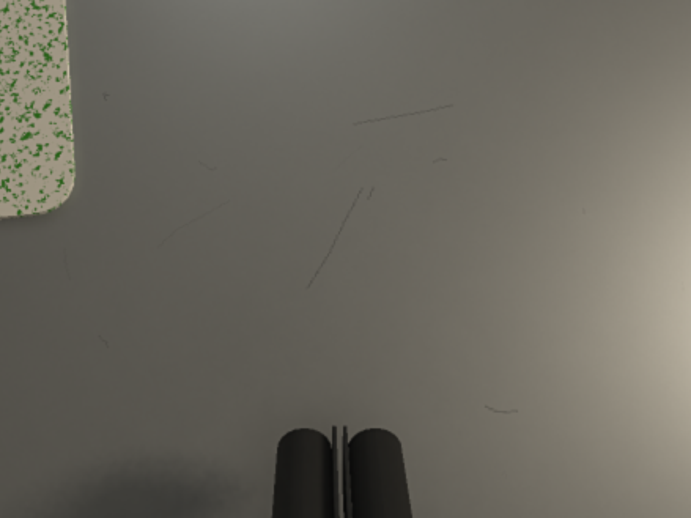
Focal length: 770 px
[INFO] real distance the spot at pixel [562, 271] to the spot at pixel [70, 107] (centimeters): 11
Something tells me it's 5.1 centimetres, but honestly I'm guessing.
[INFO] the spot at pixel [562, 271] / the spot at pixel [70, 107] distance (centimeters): 11
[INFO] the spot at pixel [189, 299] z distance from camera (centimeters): 15.6
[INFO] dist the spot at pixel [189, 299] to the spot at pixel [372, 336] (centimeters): 3.8
